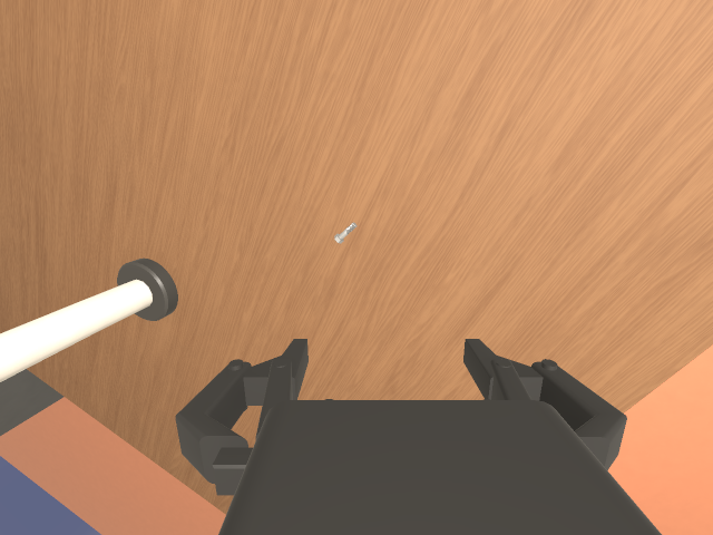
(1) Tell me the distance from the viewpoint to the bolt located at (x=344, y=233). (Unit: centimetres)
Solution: 34.2 cm
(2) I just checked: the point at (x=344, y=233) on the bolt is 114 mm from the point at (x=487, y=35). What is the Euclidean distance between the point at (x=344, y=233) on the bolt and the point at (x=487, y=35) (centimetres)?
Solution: 11.4 cm
